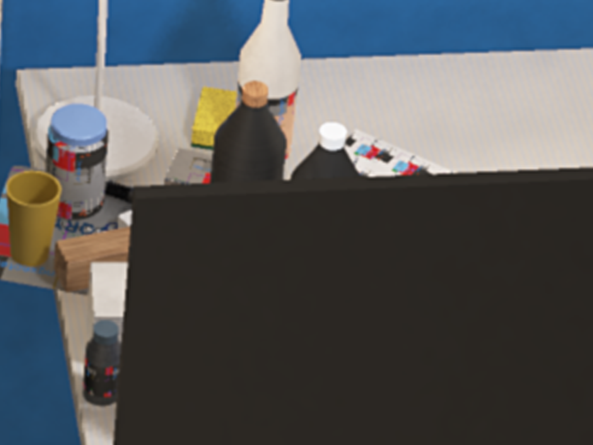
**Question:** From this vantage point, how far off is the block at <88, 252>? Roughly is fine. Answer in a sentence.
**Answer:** The camera is 4.8 metres from the block at <88, 252>.

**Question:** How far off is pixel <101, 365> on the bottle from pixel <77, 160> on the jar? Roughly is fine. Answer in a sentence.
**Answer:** That's roughly 0.3 metres.

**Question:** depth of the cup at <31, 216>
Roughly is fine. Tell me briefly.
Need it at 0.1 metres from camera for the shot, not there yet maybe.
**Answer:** Maybe 4.8 metres.

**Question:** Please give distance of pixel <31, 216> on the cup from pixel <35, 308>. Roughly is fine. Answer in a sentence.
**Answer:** They're about 0.8 metres apart.

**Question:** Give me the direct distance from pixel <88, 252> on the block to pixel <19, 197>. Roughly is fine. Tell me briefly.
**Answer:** Straight line: 0.1 metres.

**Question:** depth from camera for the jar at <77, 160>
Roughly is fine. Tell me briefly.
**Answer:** 4.9 metres or so.

